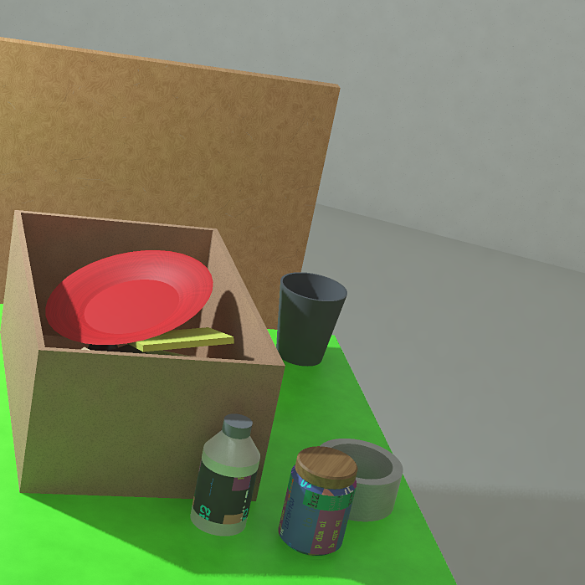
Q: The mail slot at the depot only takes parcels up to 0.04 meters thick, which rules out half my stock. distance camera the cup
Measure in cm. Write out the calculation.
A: Physical size ≈ 13.0 cm
Edges: (306, 366), (315, 273)
Apparent size = √((315 − 306)² + (366 − 273)²) = 93 px
Focal length ≈ 1390 px
Depth = focal length × physical size / apparent size = 1390 × 13.0 / 93 = 194.3 cm
